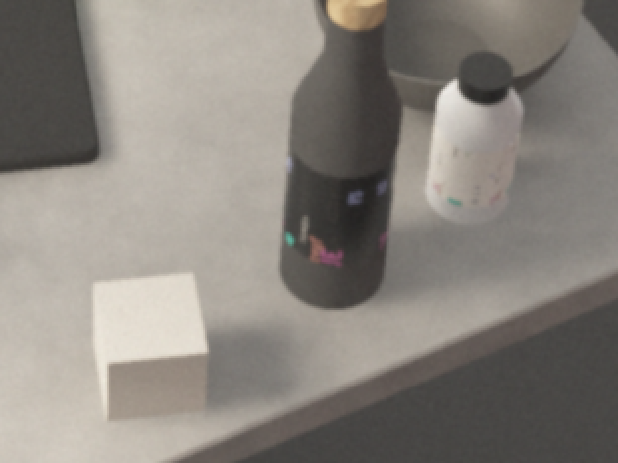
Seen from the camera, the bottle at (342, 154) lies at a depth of 1.5 meters.
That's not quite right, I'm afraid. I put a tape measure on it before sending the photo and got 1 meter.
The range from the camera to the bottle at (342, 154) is 1 meter.
